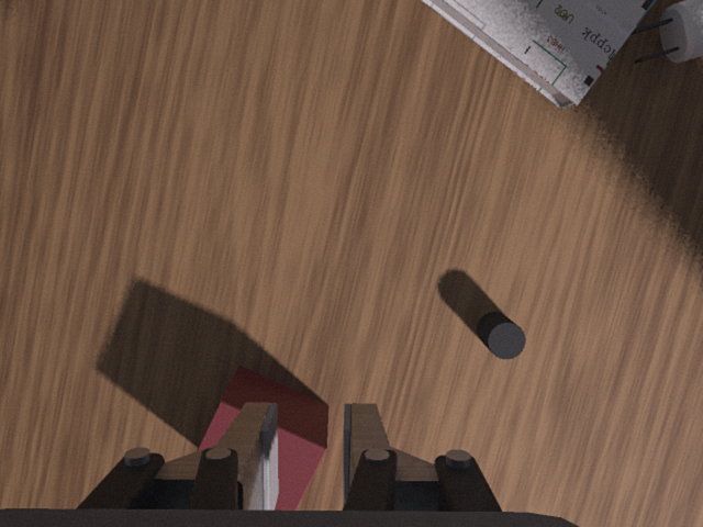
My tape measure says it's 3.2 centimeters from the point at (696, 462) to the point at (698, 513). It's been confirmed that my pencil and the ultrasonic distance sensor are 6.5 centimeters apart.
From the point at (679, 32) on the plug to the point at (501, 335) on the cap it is 17.5 centimeters.
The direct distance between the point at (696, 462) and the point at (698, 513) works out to 3.2 centimeters.
